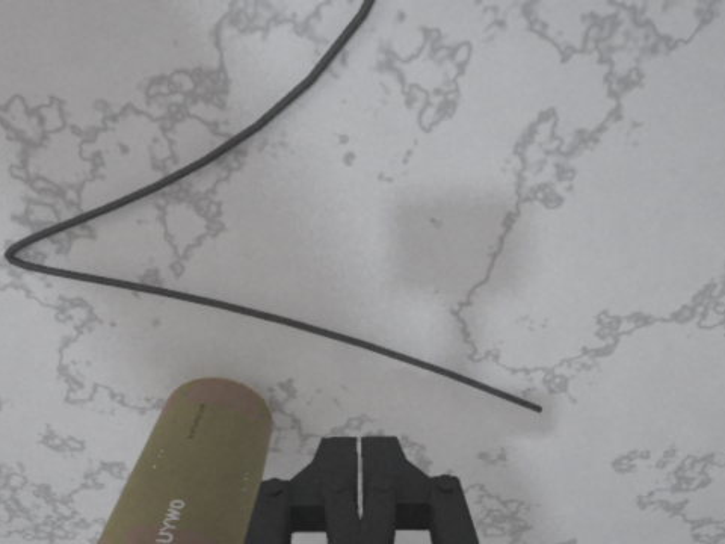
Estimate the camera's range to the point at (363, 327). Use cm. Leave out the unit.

23.1

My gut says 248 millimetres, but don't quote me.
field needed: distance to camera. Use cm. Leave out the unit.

23.1

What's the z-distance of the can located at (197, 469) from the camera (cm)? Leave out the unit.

19

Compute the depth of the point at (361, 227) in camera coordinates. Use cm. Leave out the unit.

21

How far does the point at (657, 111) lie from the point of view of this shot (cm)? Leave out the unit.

19

